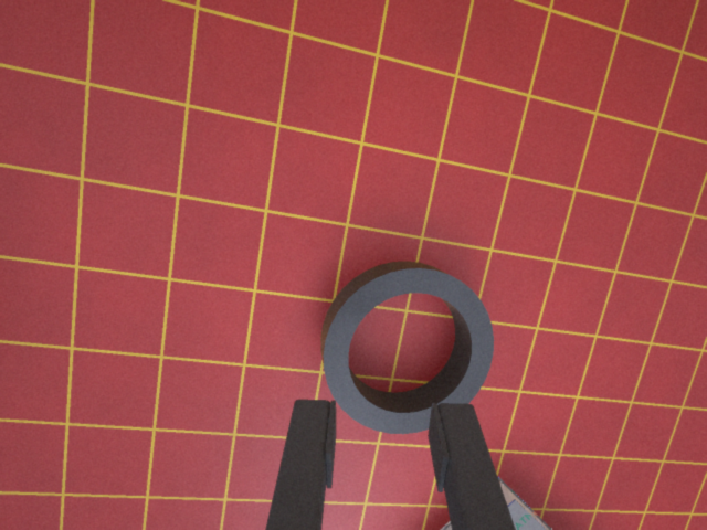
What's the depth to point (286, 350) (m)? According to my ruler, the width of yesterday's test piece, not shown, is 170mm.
0.228 meters.
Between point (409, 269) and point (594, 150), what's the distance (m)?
0.149 meters.
